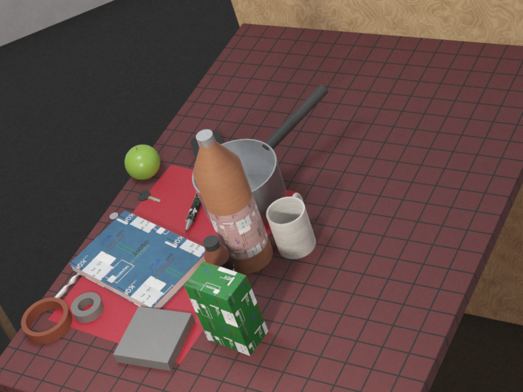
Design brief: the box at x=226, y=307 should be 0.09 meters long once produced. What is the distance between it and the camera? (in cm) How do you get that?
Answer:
True size: about 17.8 cm
Edges: (207, 262), (248, 355)
Size in the image = sqrt((248 - 207)^2 + (355 - 262)^2) = 102 px
Focal length: about 1190 px
Depth = focal length * true size / size in the image = 1190 * 17.8 / 102 = 207.7 cm
